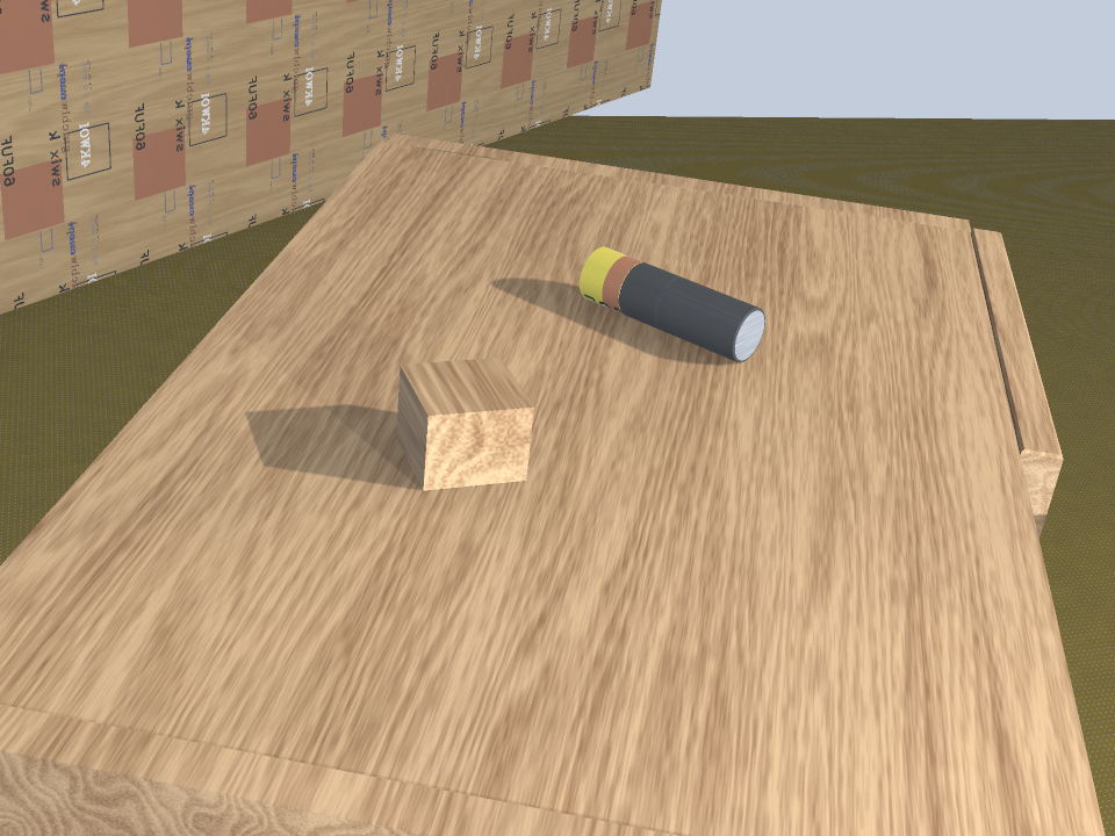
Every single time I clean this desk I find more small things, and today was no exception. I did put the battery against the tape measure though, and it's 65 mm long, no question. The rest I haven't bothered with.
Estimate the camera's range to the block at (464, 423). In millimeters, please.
390

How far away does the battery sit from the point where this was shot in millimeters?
485

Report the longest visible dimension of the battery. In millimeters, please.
65

